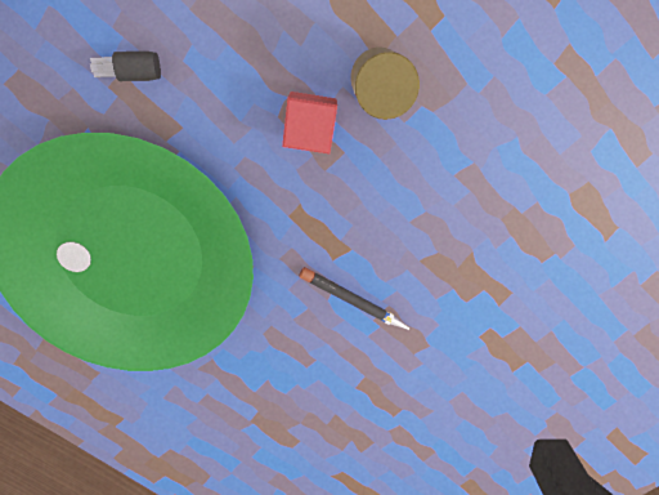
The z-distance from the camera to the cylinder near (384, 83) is 277 millimeters.
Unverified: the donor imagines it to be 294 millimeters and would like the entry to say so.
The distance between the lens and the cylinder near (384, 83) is 277 millimeters.
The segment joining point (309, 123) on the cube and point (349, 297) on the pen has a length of 145 millimeters.
